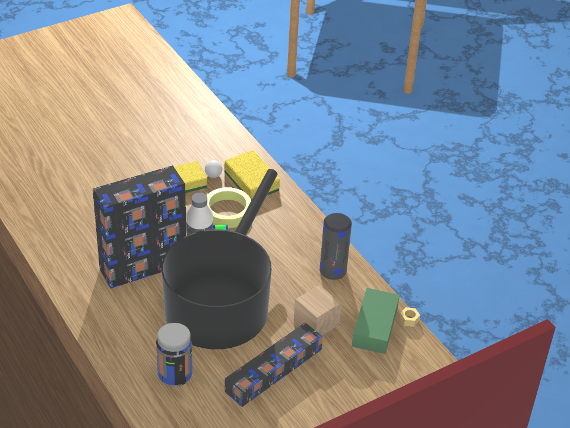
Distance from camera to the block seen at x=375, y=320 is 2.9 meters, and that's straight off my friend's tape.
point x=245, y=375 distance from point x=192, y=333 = 0.2 meters
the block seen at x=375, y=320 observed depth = 2.9 meters
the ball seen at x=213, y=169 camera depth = 3.3 meters
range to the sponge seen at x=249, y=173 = 3.3 meters
